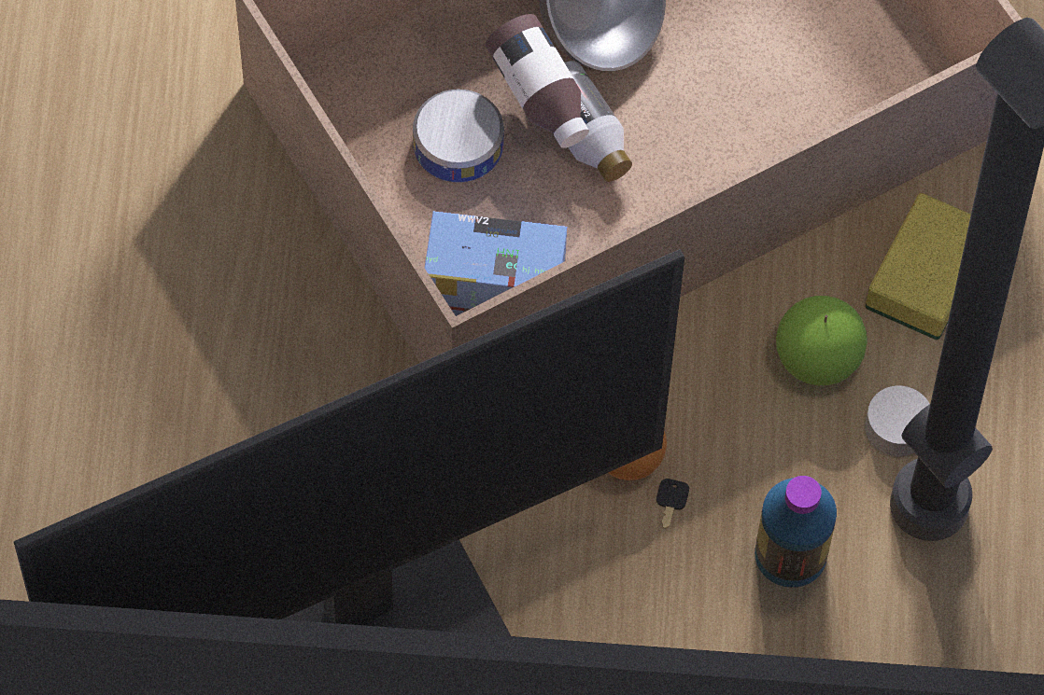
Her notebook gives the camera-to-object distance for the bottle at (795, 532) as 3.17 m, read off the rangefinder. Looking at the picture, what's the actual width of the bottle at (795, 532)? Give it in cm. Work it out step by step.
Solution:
Distance from the camera ≈ 317.0 cm (your figure)
Edges: (759, 524), (831, 538)
Apparent size = √((831 − 759)² + (538 − 524)²) = 73 px
Focal length ≈ 3680 px
True size = distance from the camera × apparent size ÷ focal length = 317.0 × 73 ÷ 3680 = 6.3 cm
